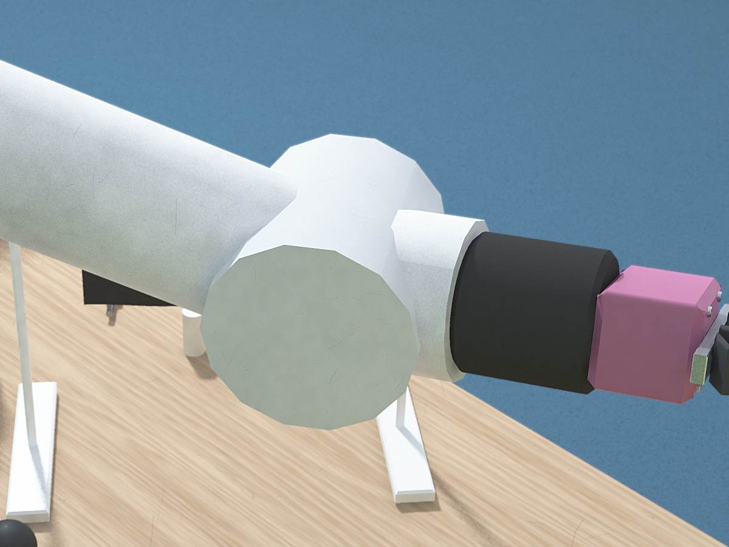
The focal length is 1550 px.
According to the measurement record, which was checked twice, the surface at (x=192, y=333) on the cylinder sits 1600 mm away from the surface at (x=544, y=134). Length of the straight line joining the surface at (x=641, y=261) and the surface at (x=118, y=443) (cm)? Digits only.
138.6
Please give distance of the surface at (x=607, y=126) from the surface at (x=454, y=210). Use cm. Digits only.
42
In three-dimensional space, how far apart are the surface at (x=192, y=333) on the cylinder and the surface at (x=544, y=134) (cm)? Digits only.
160
